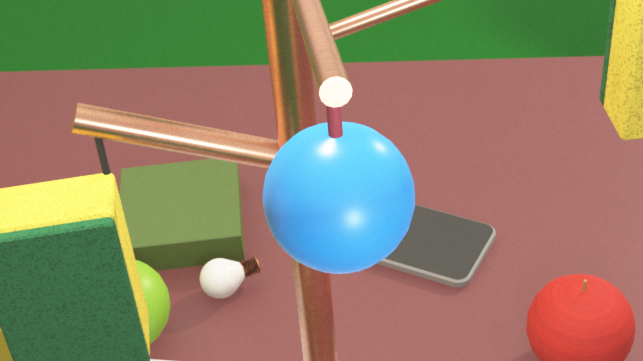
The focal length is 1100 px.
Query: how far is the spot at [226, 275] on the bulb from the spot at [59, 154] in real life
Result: 0.272 m.
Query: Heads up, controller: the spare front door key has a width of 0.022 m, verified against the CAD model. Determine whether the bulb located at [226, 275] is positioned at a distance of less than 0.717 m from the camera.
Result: No.
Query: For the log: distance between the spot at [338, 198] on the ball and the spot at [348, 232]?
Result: 0.009 m.
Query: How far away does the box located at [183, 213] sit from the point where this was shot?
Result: 0.916 m.
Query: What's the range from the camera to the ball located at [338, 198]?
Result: 0.269 m.
